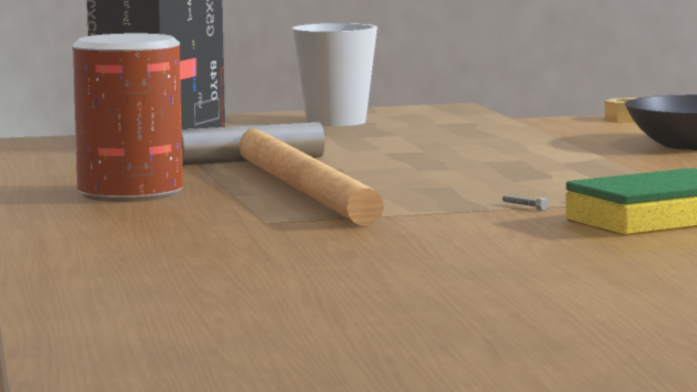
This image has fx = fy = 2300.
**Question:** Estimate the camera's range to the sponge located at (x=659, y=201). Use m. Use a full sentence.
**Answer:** The camera depth at the sponge located at (x=659, y=201) is 1.45 metres.

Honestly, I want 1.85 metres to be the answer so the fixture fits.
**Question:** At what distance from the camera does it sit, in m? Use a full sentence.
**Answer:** The sponge located at (x=659, y=201) sits 1.45 metres from the camera.

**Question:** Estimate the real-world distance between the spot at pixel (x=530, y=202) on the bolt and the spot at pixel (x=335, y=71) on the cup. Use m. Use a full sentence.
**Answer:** The 3D distance between the spot at pixel (x=530, y=202) on the bolt and the spot at pixel (x=335, y=71) on the cup comes to 0.43 metres.

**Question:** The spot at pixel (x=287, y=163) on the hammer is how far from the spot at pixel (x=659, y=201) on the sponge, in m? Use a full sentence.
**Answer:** The vector from the spot at pixel (x=659, y=201) on the sponge to the spot at pixel (x=287, y=163) on the hammer has a length of 0.3 metres.

